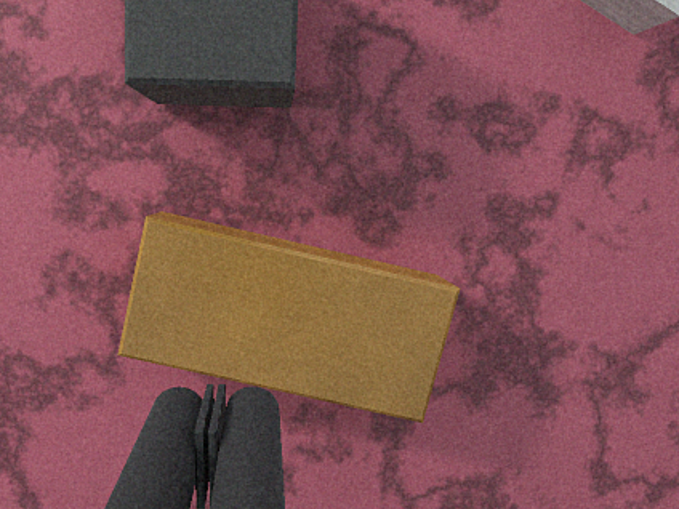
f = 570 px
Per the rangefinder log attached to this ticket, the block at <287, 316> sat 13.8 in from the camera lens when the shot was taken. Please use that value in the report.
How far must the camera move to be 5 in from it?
8.8 in
